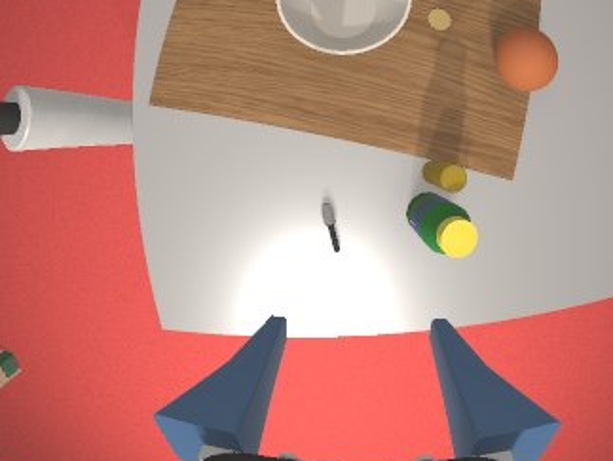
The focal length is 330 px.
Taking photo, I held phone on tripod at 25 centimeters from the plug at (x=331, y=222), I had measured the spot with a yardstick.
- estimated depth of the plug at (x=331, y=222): 25 centimeters
